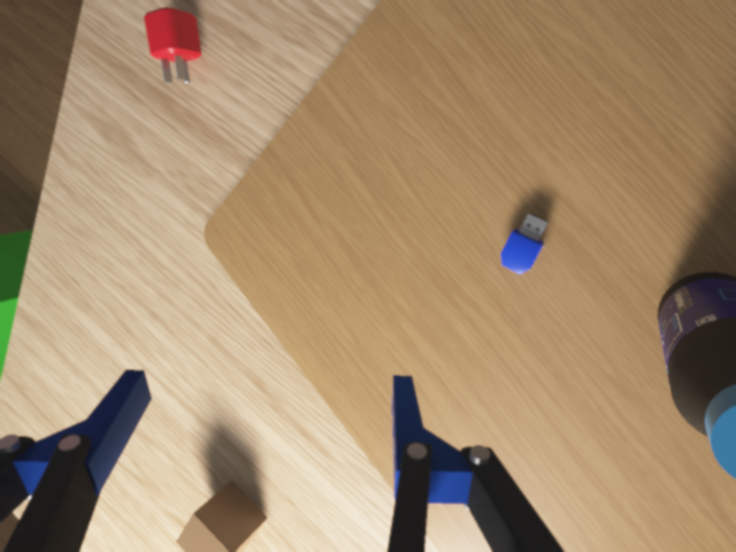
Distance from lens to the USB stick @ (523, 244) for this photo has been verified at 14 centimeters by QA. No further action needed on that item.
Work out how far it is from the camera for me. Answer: 14 centimeters
